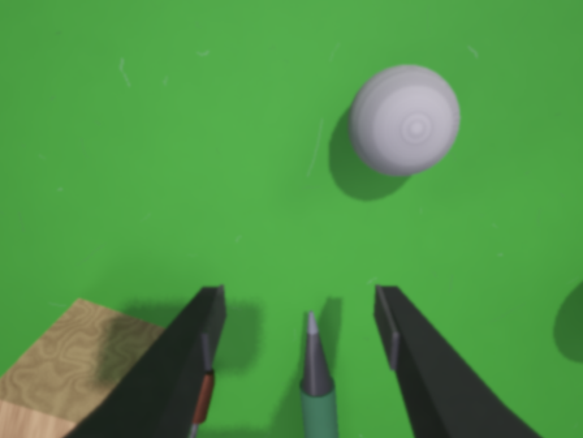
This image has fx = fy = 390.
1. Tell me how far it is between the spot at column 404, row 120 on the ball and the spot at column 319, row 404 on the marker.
It's about 14.2 cm.
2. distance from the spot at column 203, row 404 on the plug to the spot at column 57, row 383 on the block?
~7.8 cm
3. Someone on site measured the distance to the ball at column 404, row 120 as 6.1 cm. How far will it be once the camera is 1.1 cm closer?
It works out to 5 cm.
